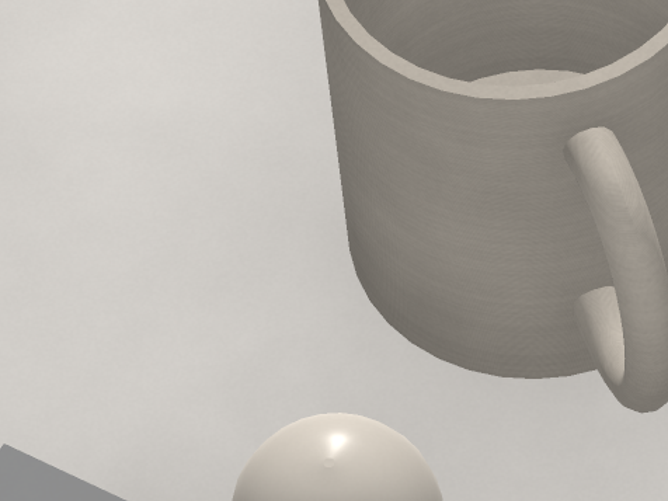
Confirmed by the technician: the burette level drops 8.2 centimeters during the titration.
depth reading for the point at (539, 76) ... 97.5 centimeters
